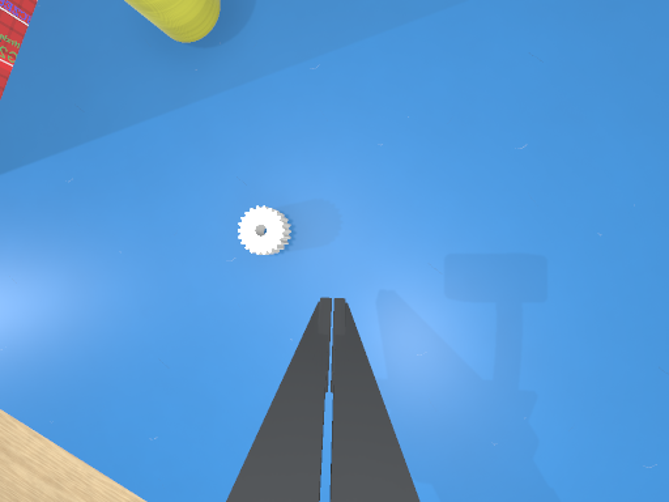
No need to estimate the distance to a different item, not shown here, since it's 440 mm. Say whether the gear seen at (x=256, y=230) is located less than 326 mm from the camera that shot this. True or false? true
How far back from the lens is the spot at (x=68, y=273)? ~284 mm
